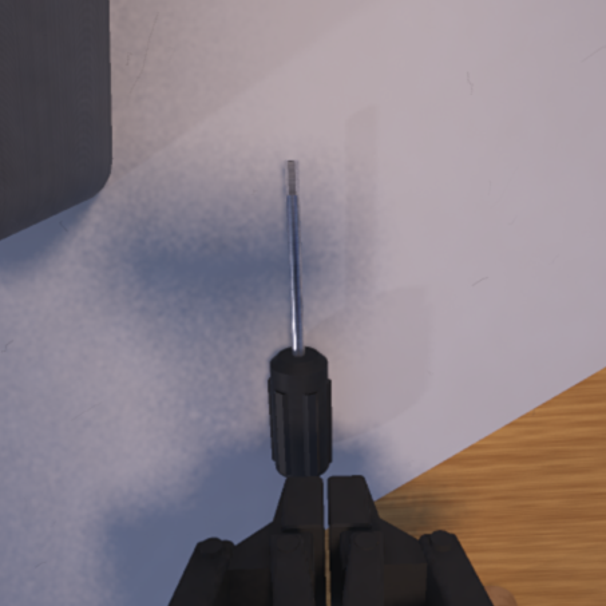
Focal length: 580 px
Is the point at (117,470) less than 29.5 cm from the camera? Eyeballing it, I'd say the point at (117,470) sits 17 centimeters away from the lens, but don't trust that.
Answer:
Yes
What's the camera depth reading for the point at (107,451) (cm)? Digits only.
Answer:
22
